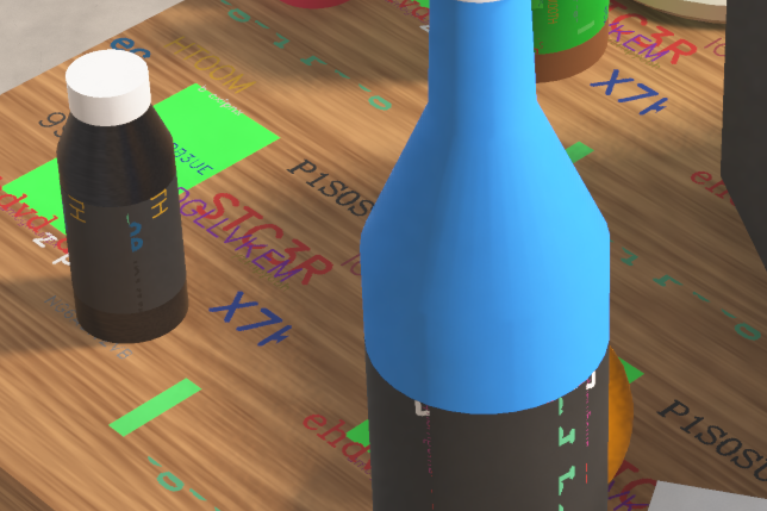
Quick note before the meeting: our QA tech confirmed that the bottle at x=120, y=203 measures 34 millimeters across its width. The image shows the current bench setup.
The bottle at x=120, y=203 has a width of 34 millimeters.
